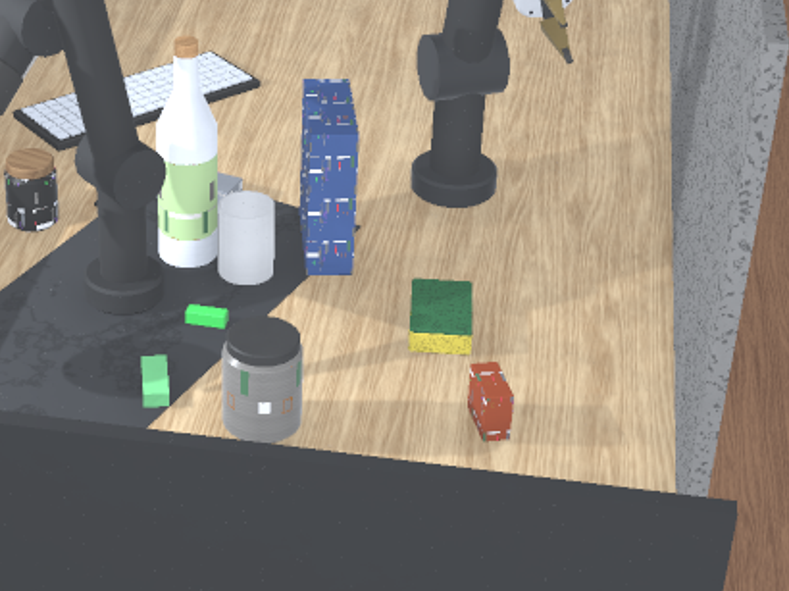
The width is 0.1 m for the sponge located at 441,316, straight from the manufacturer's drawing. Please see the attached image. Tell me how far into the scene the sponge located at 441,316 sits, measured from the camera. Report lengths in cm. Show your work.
Actual size: about 10.0 cm (given)
Endpoints: (410, 314), (471, 318)
Apparent size = sqrt((471 - 410)^2 + (318 - 314)^2) = 61 px
Focal length: about 1840 px
Depth = focal length * actual size / apparent size = 1840 * 10.0 / 61 = 301.6 cm
